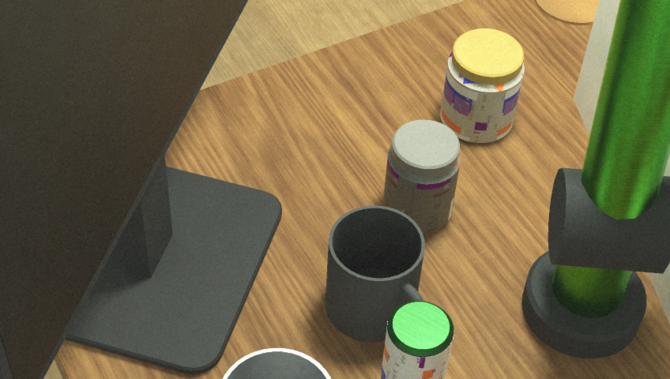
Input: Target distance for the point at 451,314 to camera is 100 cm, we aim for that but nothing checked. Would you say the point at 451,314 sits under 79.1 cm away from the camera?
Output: no
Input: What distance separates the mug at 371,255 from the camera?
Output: roughly 112.4 cm
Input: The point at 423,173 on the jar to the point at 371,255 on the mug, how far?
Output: roughly 9.2 cm
